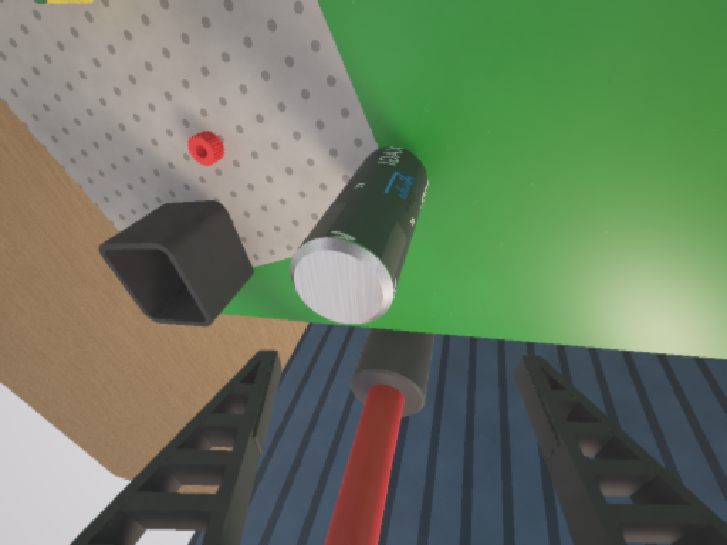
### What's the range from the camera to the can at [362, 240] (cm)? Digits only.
15.6

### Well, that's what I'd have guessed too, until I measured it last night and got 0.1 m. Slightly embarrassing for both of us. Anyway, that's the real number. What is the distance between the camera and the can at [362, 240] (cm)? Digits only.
10

